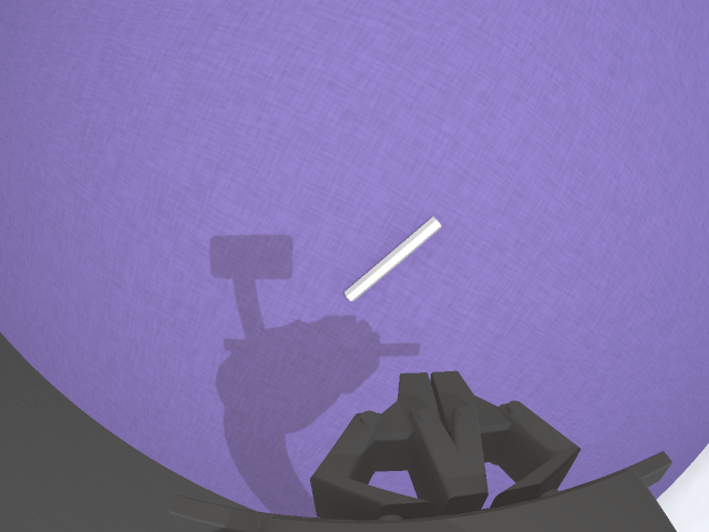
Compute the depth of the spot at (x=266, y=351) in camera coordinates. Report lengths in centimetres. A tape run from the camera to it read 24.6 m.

I think there's been a mix-up: it looks like 24.6 cm, not 24.6 m.

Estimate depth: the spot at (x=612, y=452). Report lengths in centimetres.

28 cm

